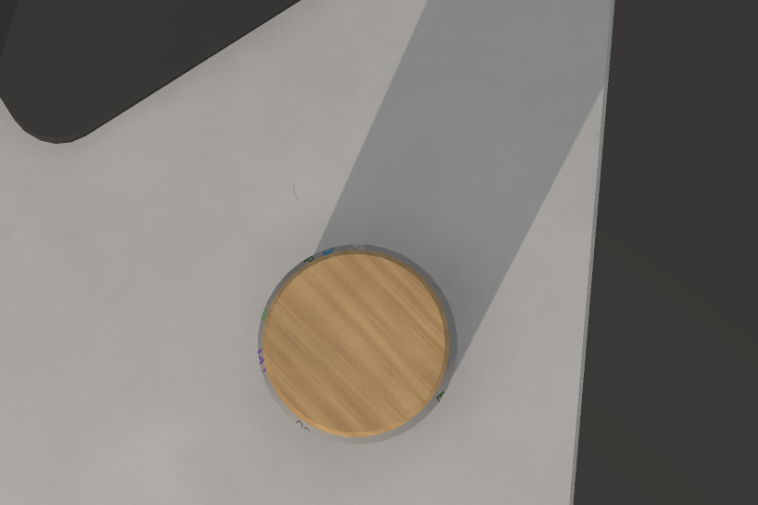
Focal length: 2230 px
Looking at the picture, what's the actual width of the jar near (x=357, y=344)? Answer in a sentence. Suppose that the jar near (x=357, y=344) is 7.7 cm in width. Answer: It's 7.7 cm.
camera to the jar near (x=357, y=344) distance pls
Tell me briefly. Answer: 85.2 cm from the camera.
